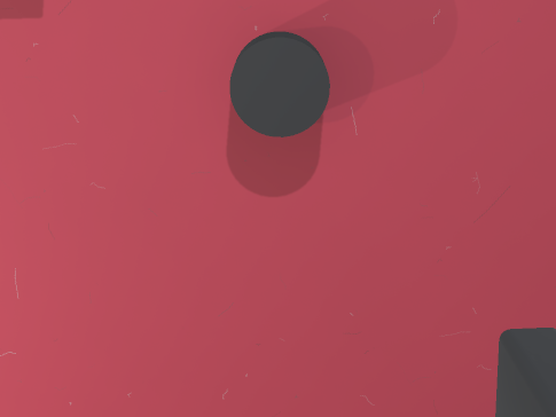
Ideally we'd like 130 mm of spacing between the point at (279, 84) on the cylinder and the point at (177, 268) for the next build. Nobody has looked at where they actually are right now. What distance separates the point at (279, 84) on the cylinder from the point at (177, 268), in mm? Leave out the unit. 129
